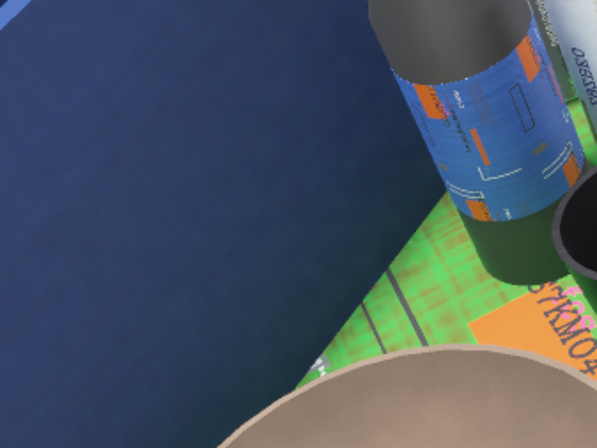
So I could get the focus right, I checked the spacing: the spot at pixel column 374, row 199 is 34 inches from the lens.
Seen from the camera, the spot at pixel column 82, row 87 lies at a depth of 27 inches.
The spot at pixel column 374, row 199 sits 34 inches from the camera.
